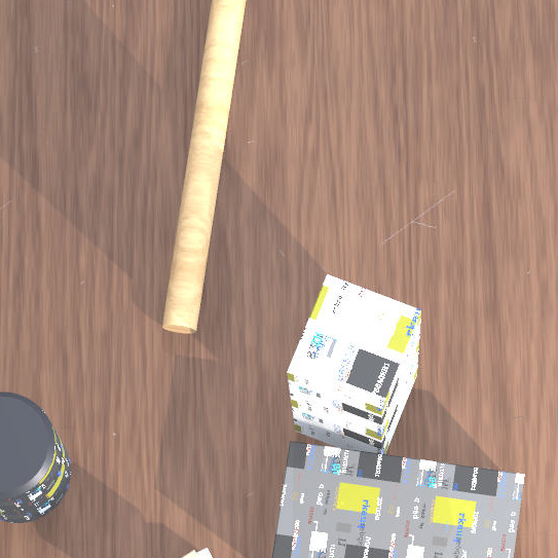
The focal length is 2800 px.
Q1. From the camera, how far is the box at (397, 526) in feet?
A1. ~6.3 feet

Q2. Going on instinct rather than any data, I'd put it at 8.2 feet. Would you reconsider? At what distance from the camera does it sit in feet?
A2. ~6.3 feet

